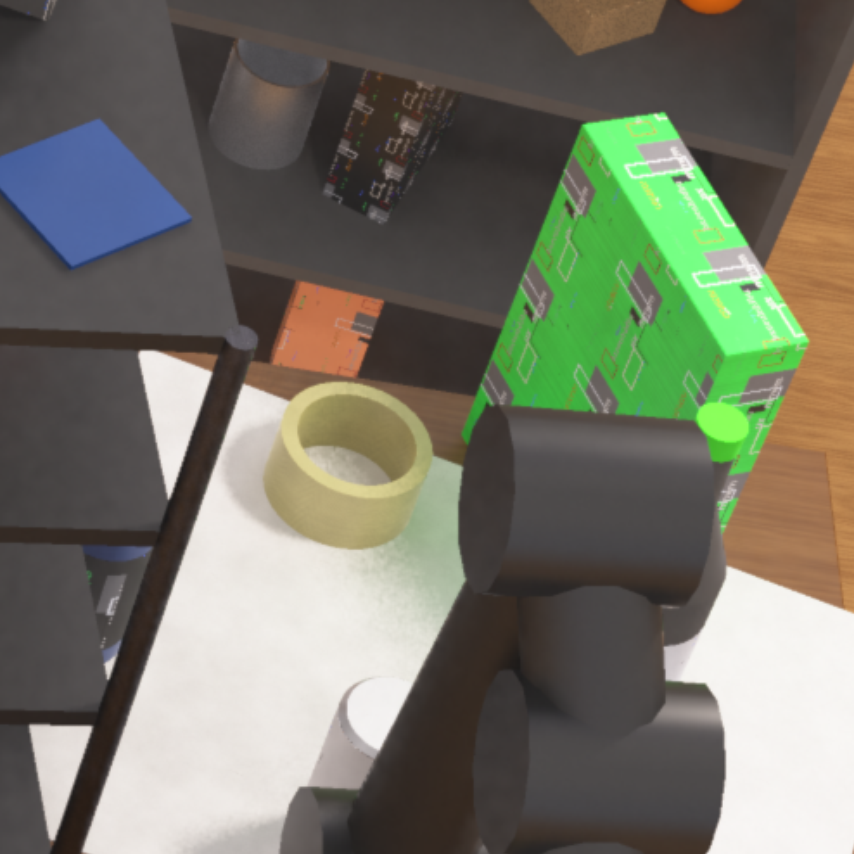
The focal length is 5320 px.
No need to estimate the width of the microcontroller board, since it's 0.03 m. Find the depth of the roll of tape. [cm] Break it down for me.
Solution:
Physical span ~ 9.3 cm
Endpoints: (275, 440), (419, 491)
Span in pixels = sqrt((419 - 275)**2 + (491 - 440)**2) = 153 px
Depth = focal length * physical span / span in pixels = 5320 * 9.3 / 153 = 323.4 cm
